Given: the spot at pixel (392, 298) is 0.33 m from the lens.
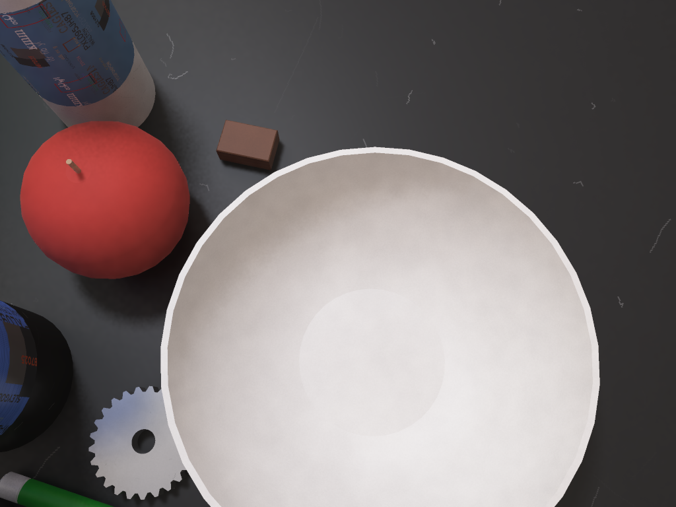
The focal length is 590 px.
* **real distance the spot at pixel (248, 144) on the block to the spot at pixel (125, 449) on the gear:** 0.18 m
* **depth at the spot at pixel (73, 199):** 0.27 m
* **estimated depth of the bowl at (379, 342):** 0.32 m
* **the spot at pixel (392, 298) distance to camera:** 0.33 m
